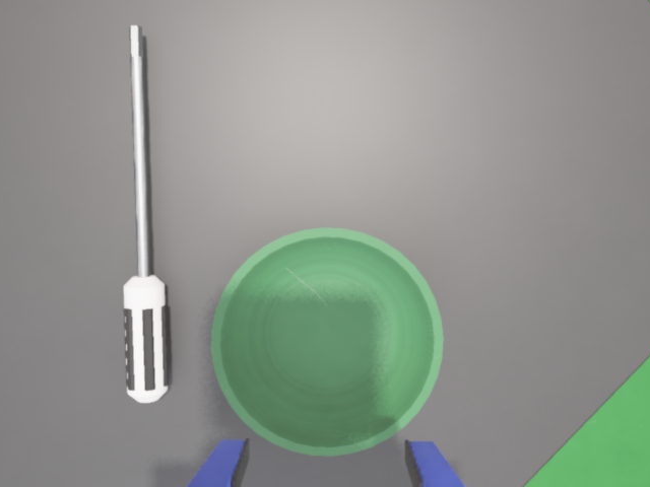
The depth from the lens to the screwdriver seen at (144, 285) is 19.3 centimetres.
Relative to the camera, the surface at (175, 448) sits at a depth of 21.1 centimetres.
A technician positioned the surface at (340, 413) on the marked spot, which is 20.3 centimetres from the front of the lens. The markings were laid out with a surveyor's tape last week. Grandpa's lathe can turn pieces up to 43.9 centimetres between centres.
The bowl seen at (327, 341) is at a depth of 20.5 centimetres.
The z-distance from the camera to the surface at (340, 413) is 20.3 centimetres.
